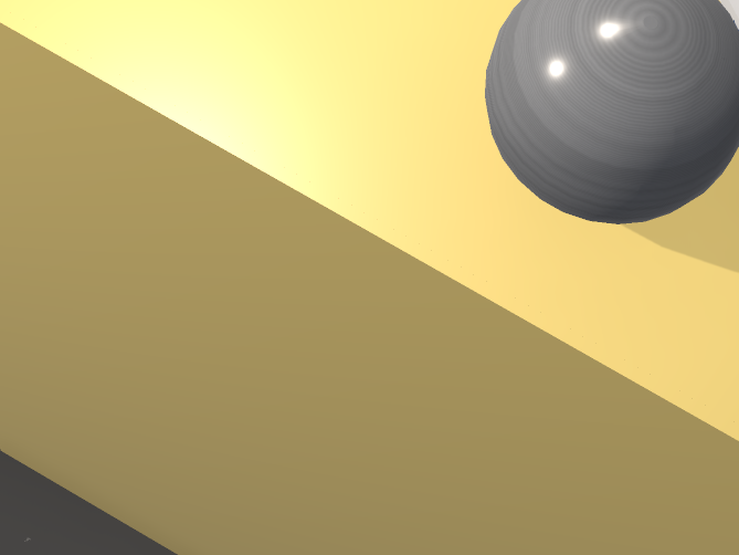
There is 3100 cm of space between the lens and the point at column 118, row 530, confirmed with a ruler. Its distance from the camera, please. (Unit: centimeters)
That 3100 cm doesn't fit this picture. I'd estimate 91.2 cm.
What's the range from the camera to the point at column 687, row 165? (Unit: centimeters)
39.7 cm
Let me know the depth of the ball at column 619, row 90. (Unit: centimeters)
38.7 cm
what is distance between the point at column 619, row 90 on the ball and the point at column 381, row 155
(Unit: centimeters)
8 cm
